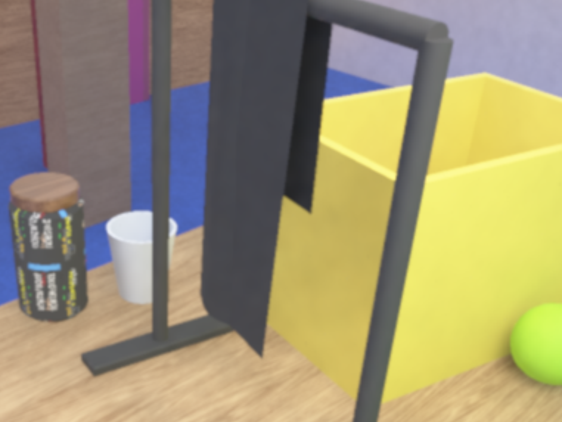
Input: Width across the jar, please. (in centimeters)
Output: 7 centimetres.
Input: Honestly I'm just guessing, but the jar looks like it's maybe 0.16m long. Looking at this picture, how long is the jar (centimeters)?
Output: 15.3 centimetres.
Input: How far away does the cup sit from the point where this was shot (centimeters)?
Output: 81.5 centimetres.
